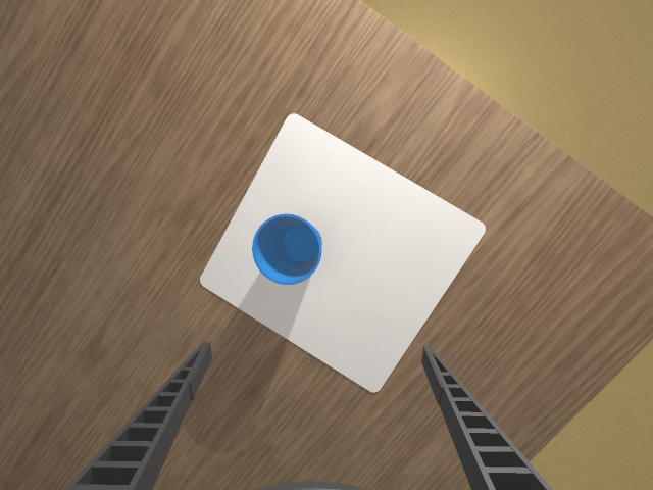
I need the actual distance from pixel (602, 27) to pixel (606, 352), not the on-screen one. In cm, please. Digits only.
134

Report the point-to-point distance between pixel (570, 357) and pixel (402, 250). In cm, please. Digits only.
27.1

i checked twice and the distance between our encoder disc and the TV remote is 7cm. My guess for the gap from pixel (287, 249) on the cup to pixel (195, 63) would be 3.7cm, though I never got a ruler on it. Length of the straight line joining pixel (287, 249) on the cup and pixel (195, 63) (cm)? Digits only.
30

